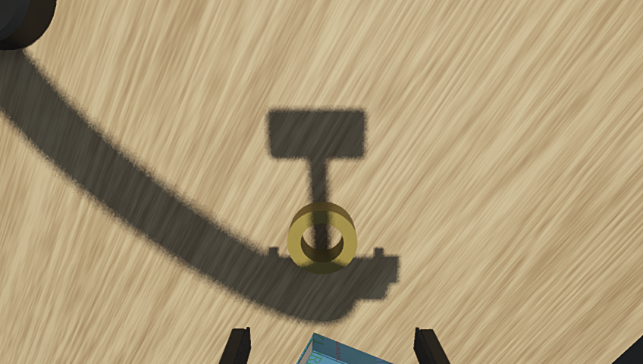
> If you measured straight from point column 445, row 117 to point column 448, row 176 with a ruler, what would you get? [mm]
44 millimeters.
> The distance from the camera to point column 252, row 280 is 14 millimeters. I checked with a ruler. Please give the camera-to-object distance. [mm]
Roughly 245 millimeters. The 14 millimeters figure must have the wrong number or unit.
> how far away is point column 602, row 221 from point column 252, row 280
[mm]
285 millimeters.
